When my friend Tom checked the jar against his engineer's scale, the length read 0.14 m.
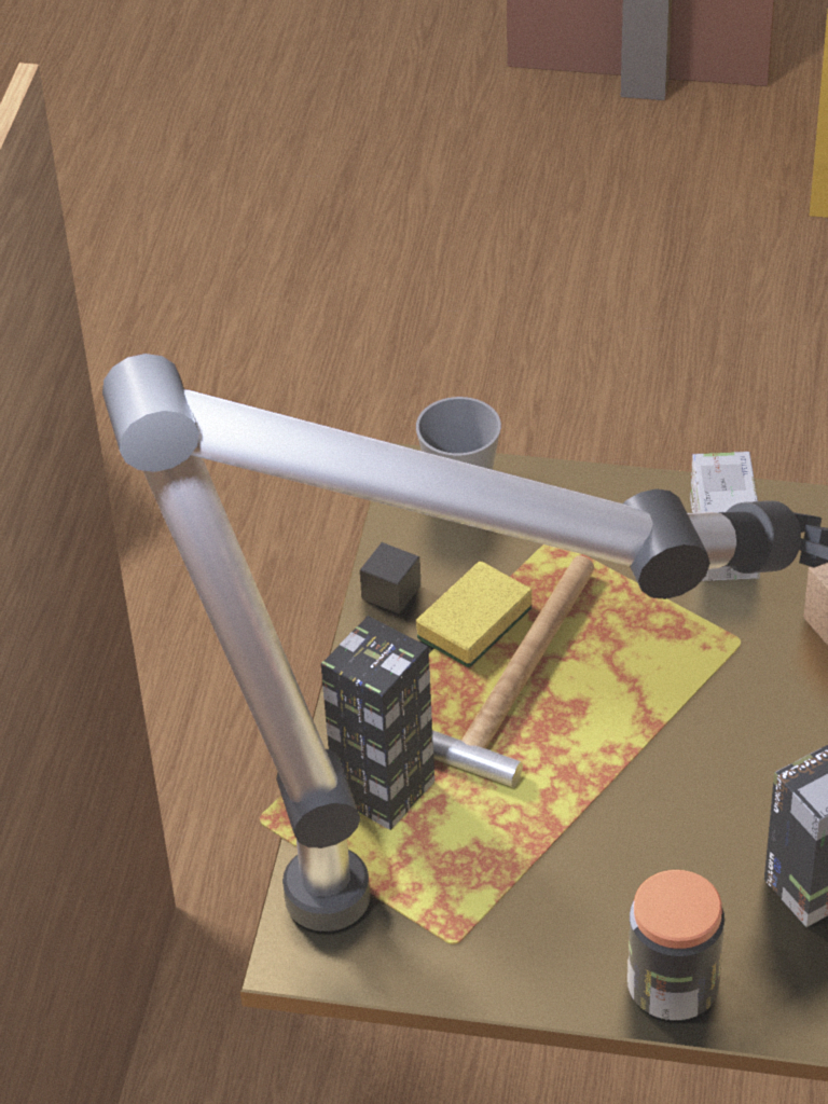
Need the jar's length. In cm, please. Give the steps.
True size = 14.0 cm (as stated)
No estimate is needed, so the answer is 14.0 cm.
